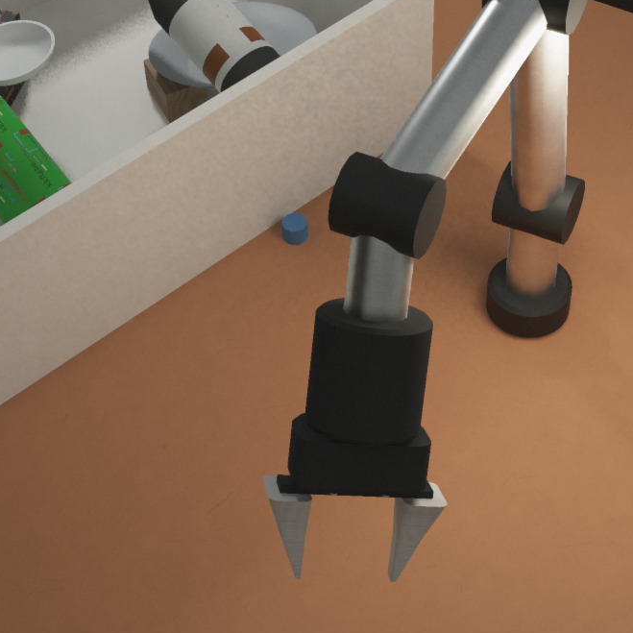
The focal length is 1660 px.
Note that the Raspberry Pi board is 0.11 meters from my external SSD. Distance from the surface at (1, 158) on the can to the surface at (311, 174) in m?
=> 0.27 meters
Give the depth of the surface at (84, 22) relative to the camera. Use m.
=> 1.64 meters
